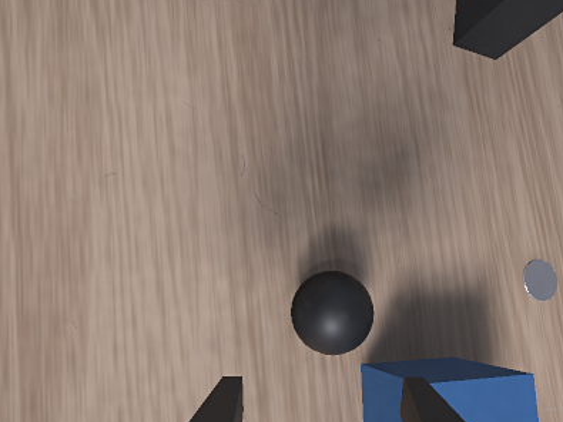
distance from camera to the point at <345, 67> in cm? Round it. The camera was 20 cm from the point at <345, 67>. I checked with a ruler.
20 cm
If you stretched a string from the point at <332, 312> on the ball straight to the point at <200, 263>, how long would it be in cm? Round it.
about 5 cm
